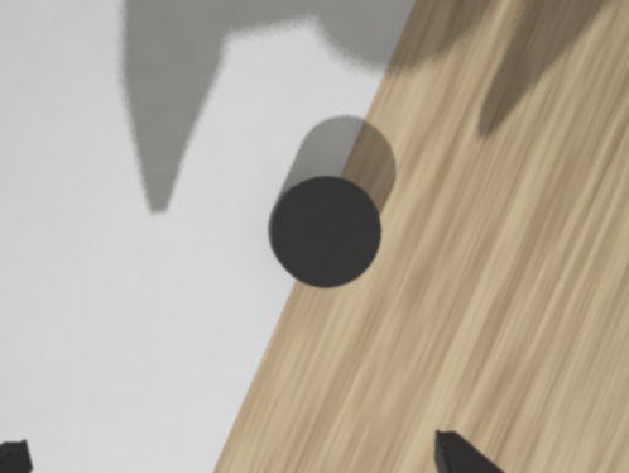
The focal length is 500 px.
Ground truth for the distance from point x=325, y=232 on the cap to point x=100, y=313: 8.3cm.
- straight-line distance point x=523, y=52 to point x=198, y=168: 13.5cm.
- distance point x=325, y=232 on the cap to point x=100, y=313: 8.3cm.
